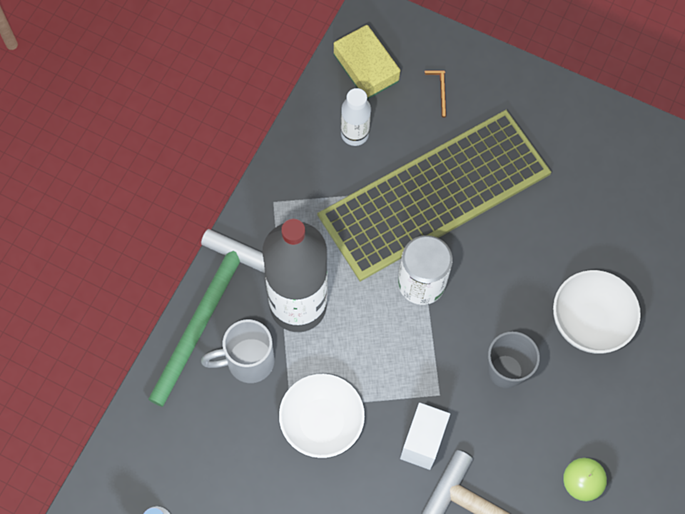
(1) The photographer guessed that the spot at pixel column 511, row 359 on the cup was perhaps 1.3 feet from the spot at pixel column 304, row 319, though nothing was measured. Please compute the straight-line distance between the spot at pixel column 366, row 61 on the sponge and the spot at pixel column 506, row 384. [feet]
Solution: around 1.9 feet
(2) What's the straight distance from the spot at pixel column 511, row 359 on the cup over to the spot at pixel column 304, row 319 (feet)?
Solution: around 1.1 feet
